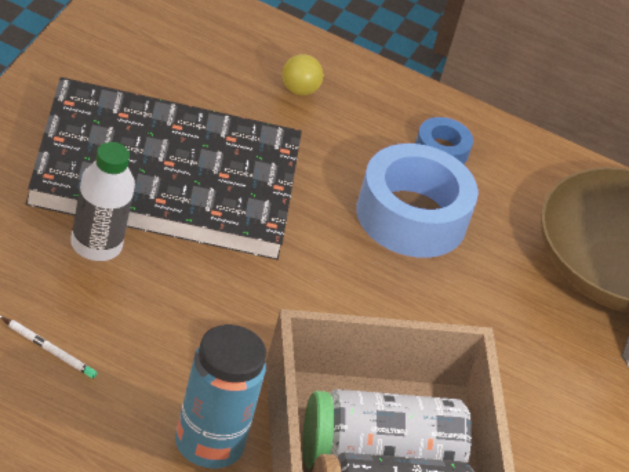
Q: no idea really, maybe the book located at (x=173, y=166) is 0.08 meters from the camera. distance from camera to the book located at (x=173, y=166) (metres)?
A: About 2.41 meters.
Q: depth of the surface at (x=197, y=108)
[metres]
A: 2.47 meters or so.
